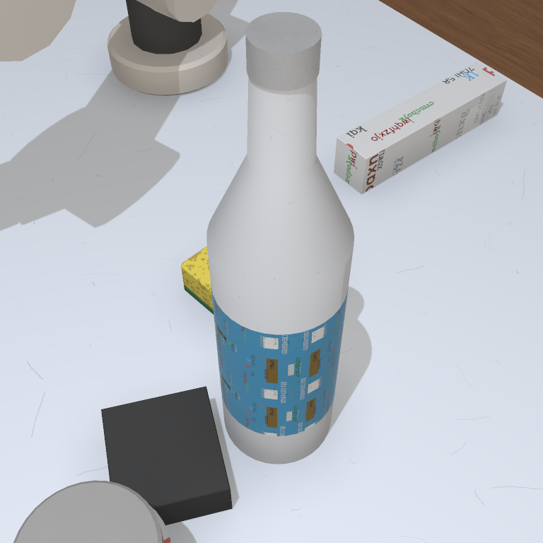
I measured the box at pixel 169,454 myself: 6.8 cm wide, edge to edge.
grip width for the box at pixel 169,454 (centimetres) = 6.8
